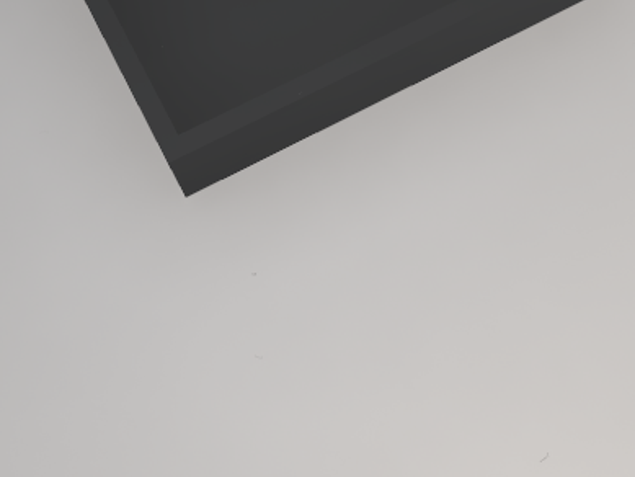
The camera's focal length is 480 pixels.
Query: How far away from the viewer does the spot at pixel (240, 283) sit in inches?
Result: approx. 6 inches
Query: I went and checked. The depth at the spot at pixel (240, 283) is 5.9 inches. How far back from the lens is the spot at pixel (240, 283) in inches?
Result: 5.9 inches
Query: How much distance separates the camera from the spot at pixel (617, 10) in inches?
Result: approx. 7.3 inches
